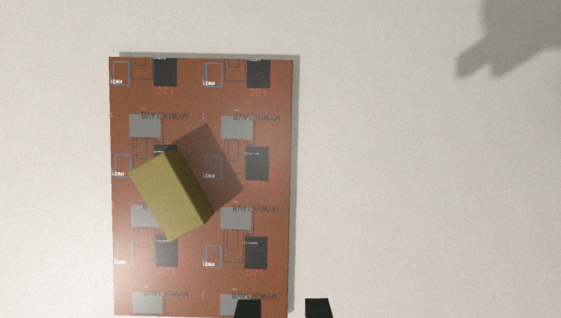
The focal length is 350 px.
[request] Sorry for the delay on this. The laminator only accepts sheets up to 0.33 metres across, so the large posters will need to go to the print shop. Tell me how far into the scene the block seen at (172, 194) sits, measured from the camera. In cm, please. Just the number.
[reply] 24.9
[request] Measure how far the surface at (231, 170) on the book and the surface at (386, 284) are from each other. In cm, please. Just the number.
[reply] 16.2
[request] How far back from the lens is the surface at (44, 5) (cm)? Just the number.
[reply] 28.5
